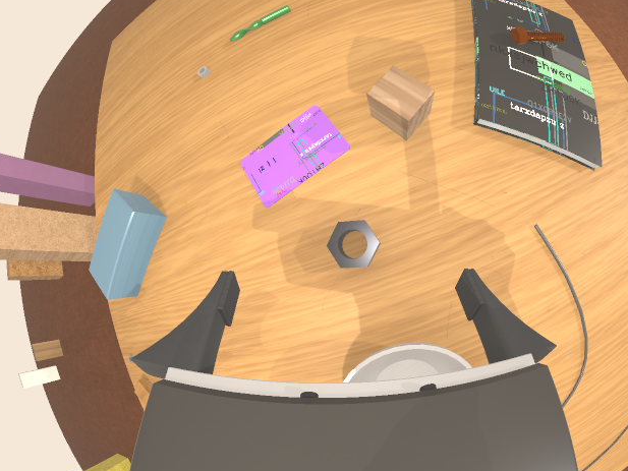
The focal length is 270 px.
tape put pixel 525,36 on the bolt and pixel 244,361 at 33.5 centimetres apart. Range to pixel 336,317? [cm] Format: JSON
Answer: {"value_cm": 16.9}
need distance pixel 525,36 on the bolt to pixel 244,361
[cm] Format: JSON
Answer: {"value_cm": 33.5}
